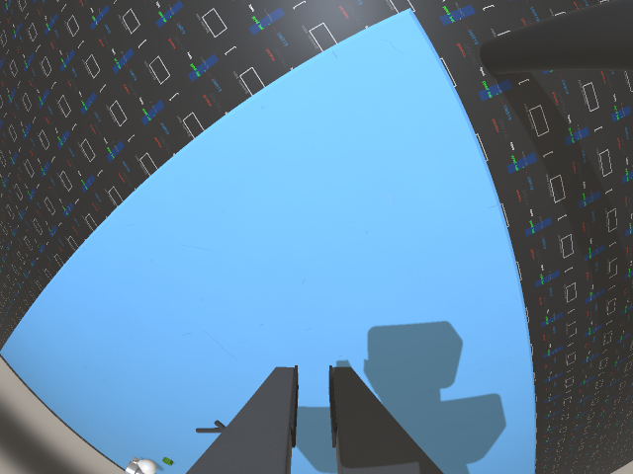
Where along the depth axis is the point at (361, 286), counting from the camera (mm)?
141 millimeters
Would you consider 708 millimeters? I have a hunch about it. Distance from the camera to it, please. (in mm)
141 millimeters
